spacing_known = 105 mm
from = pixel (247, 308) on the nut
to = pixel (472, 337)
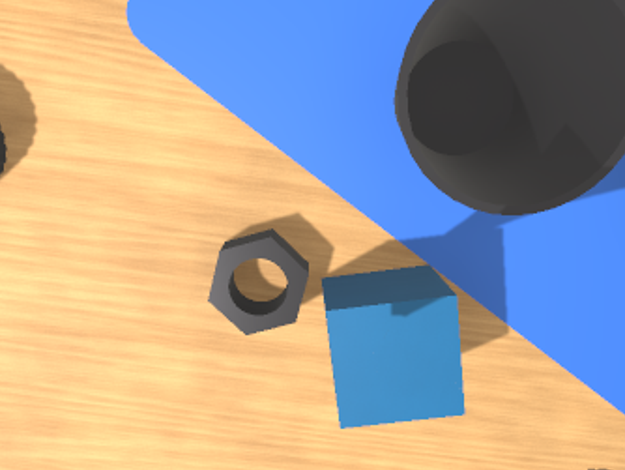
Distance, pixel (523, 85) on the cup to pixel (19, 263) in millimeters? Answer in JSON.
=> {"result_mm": 228}
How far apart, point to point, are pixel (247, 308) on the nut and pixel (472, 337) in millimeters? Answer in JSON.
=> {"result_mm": 105}
